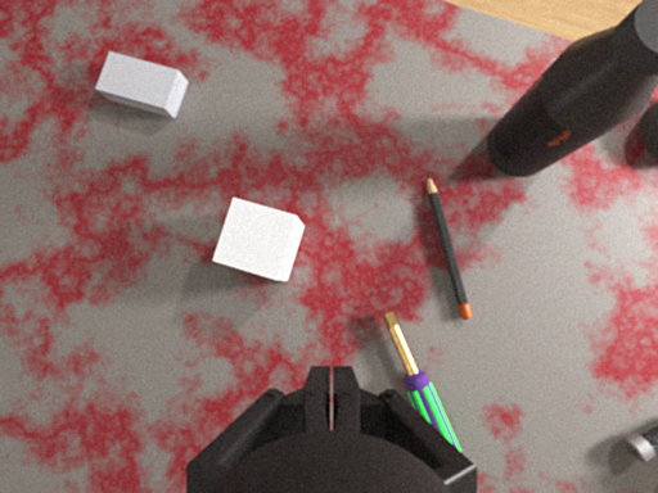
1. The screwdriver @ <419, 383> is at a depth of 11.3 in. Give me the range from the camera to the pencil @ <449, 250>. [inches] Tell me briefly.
12.1 in.
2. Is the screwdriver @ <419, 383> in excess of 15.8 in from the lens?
no
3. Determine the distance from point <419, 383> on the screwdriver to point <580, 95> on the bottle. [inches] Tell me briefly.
Straight line: 8.8 in.
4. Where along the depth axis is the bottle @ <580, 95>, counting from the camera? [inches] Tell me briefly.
That's 8.2 in.
